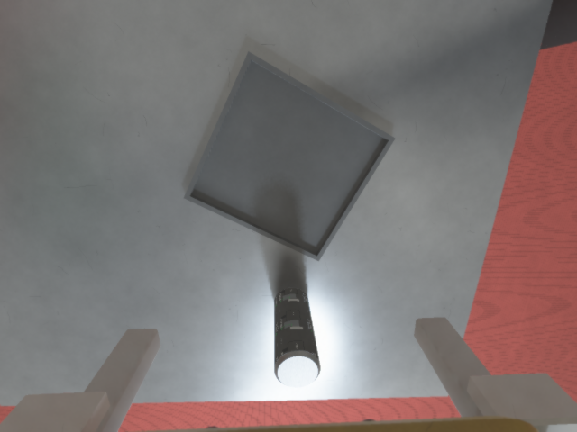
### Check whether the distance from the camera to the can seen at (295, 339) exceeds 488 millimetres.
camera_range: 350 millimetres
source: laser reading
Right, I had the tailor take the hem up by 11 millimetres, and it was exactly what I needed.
no

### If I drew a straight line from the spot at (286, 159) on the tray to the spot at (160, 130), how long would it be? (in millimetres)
159 millimetres

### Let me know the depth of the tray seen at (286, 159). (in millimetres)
392 millimetres

